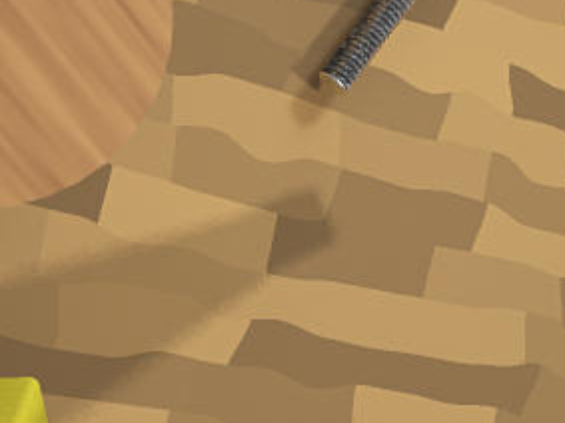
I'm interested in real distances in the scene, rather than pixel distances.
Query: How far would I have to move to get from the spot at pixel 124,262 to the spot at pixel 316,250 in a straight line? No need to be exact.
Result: approx 3 cm
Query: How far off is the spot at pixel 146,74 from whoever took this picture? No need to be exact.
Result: Estimated at 10 cm.
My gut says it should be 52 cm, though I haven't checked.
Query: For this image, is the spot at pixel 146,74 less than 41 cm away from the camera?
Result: Yes
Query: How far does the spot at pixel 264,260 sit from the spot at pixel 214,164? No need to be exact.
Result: It's about 2 cm.
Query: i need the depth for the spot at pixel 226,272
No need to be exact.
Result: The spot at pixel 226,272 sits about 18 cm away.
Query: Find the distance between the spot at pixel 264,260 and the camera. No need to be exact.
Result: About 18 cm.
